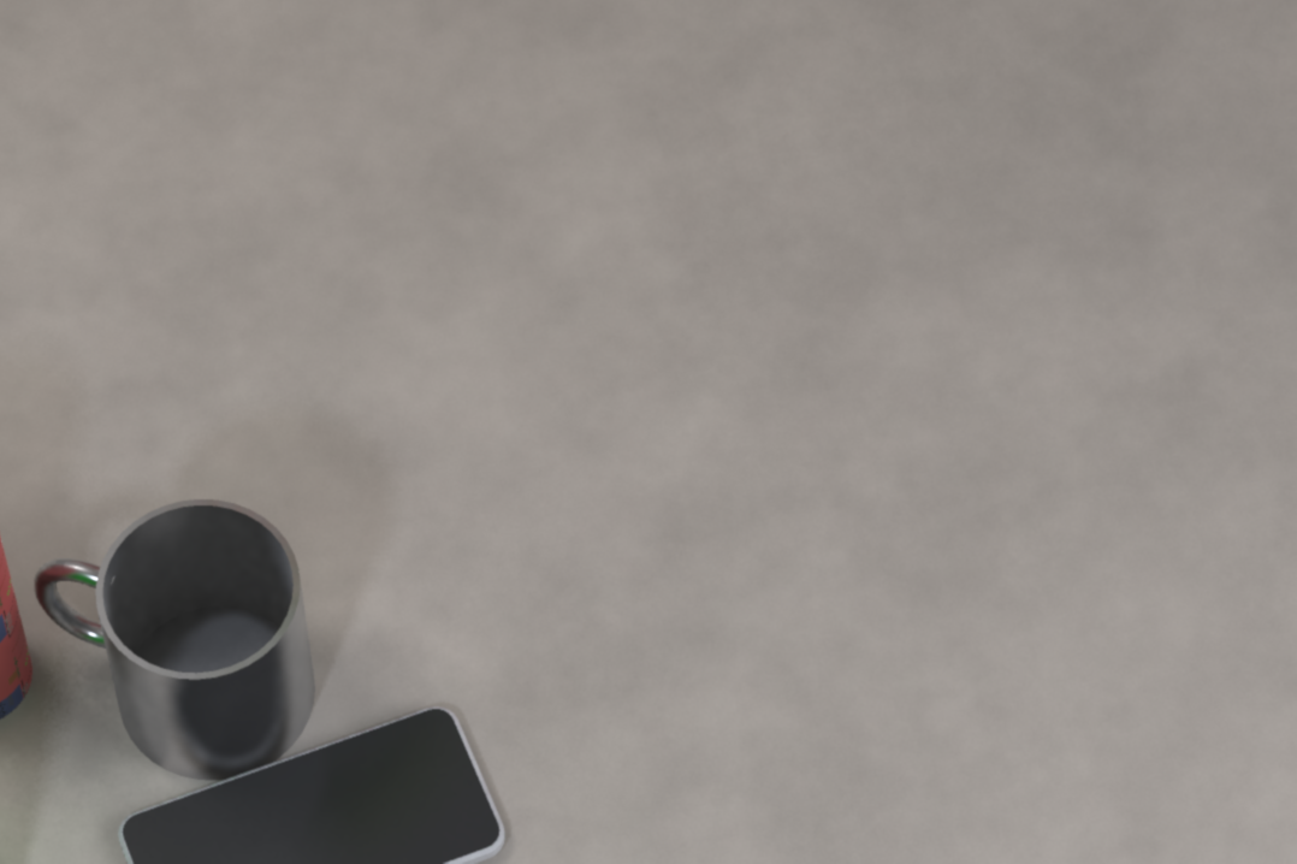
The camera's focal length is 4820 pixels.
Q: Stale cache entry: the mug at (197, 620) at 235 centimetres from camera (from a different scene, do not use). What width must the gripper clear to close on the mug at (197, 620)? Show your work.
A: Distance ≈ 208.8 cm
Endpoints: (115, 684), (301, 592)
Size in the image = √((301 − 115)² + (684 − 592)²) = 208 px
True size = distance × size in the image / focal length = 208.8 × 208 / 4820 = 9.0 cm
